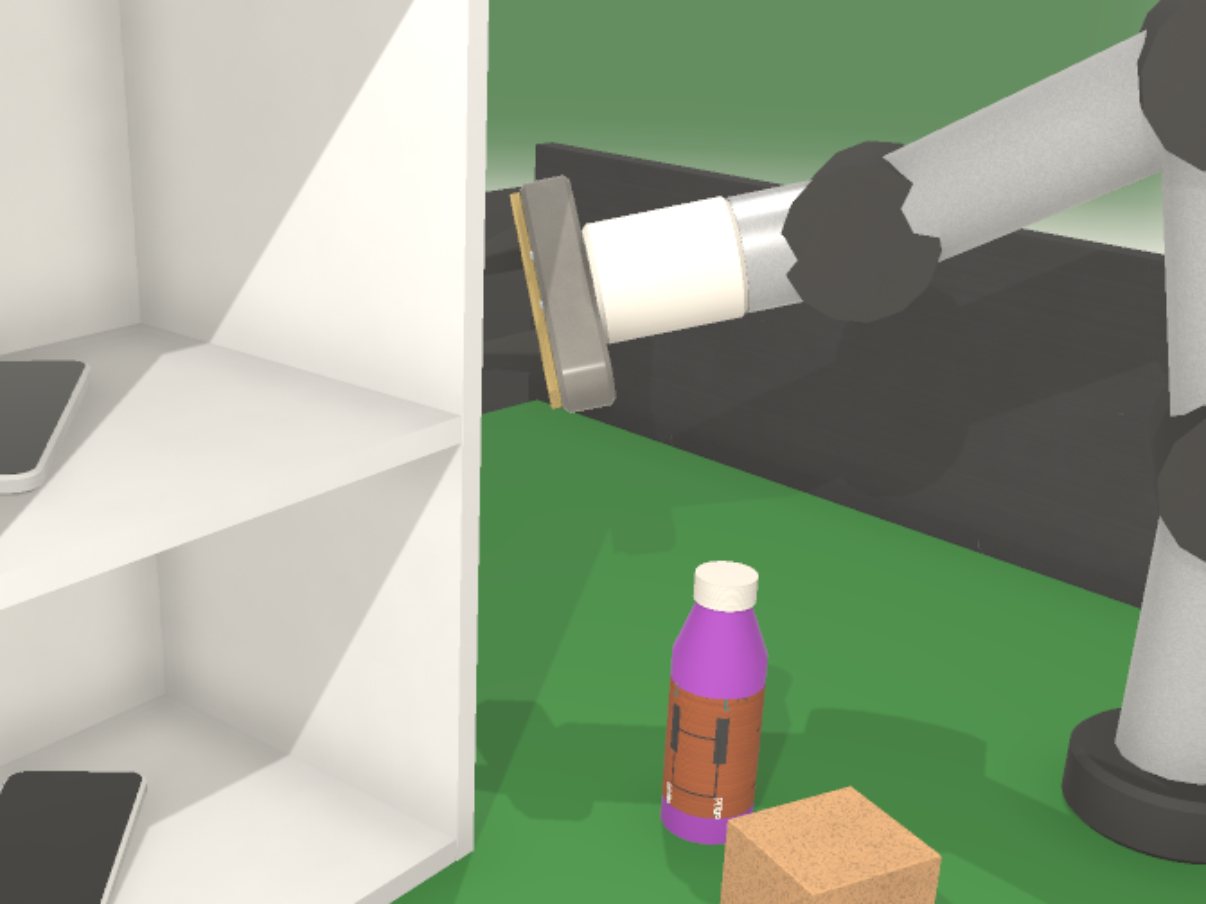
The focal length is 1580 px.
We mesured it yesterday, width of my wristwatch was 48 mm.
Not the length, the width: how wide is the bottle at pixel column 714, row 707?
45 mm or so.
